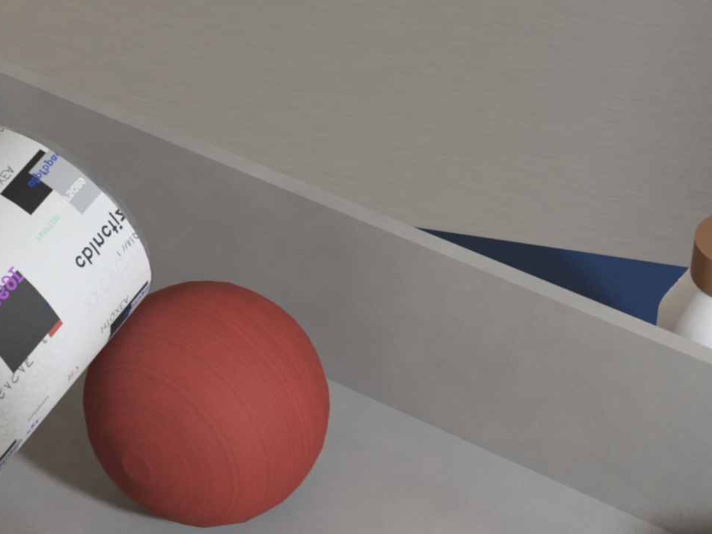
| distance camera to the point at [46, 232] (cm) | 66.4 |
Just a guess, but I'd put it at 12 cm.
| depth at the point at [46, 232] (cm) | 66.4 |
